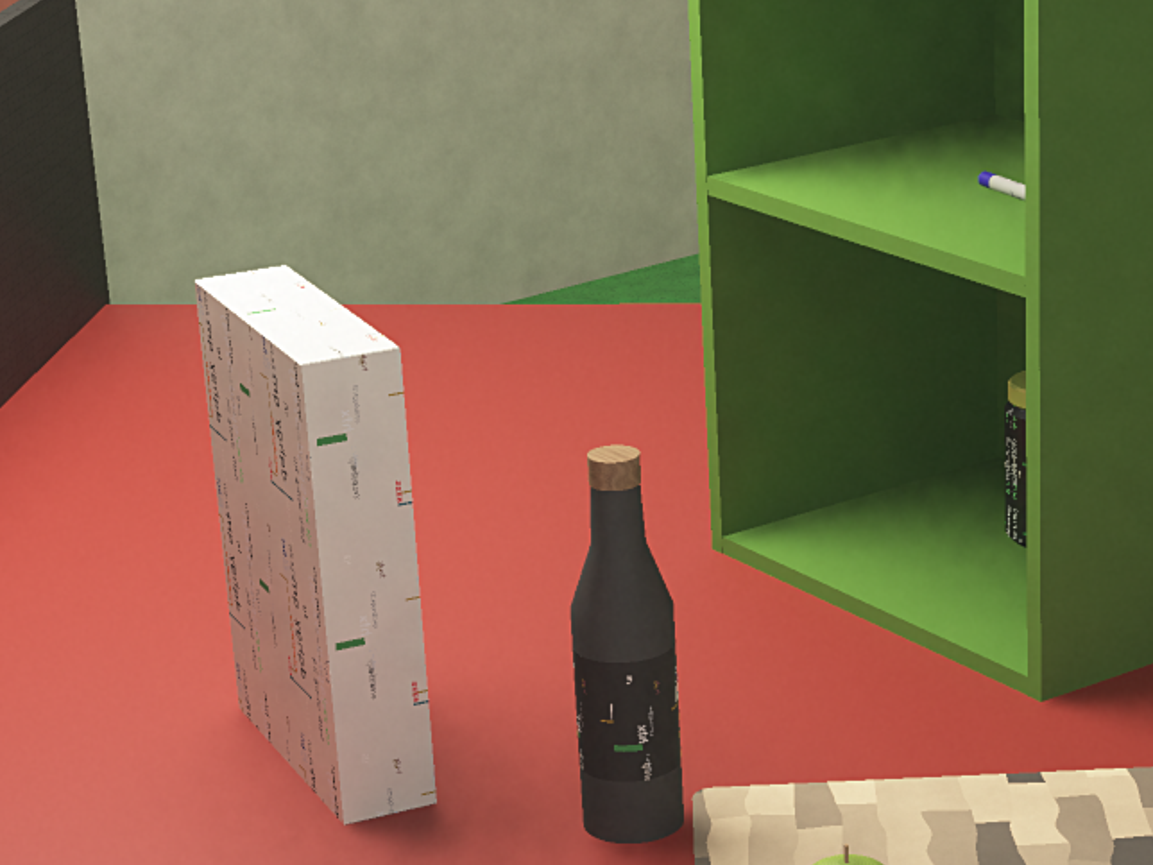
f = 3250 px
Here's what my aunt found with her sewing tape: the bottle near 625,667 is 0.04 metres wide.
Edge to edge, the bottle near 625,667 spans 0.04 metres.
